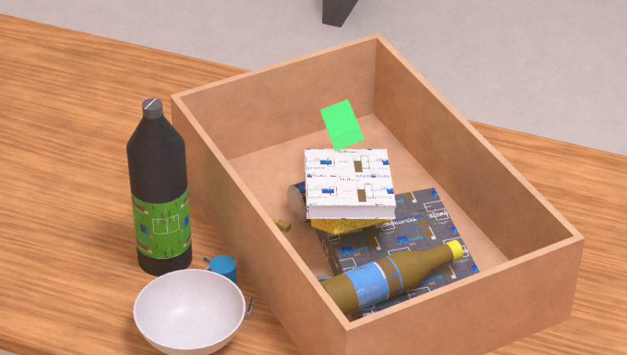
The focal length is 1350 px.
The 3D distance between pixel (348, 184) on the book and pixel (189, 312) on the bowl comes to 0.3 meters.
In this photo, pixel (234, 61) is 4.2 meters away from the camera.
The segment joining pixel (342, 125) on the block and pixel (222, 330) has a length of 0.4 meters.
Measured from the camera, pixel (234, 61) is 4.2 meters away.
